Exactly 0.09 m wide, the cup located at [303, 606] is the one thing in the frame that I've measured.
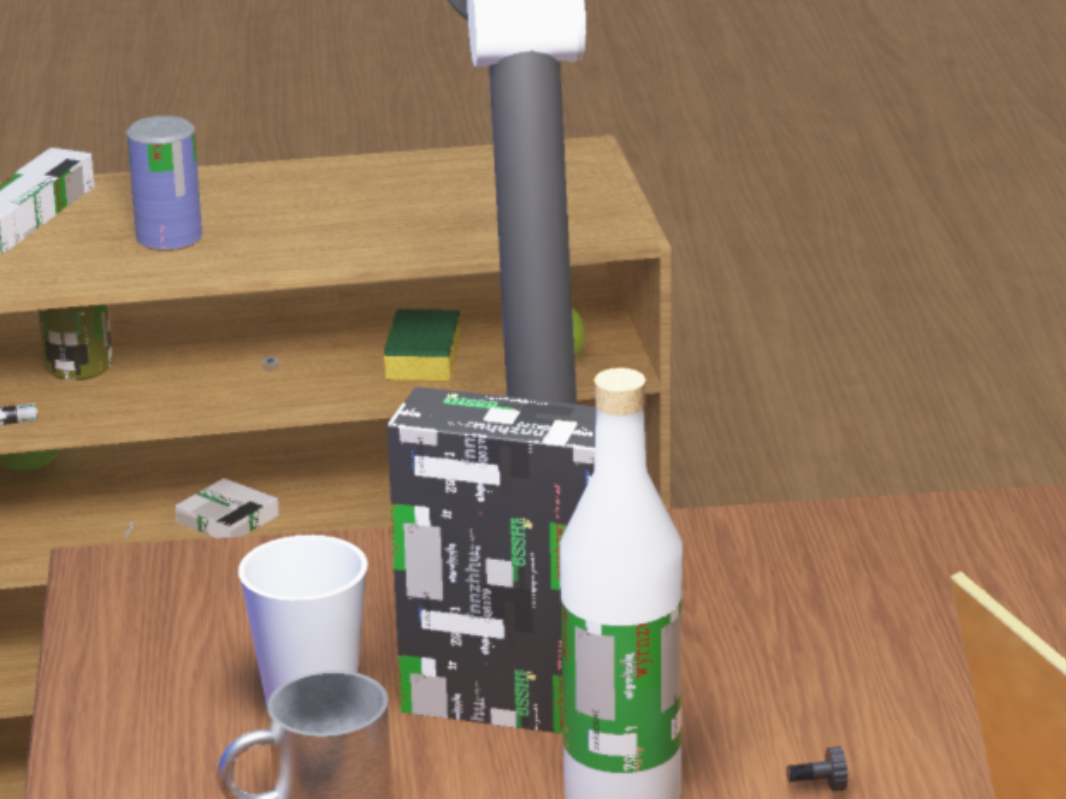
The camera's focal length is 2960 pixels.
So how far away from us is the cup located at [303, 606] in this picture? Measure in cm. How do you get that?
Physical size ≈ 9.0 cm (given)
Edges: (250, 625), (363, 602)
Size in pixels = √((363 - 250)² + (625 - 602)²) = 115 px
Depth = focal length × physical size / size in pixels = 2960 × 9.0 / 115 = 231.7 cm
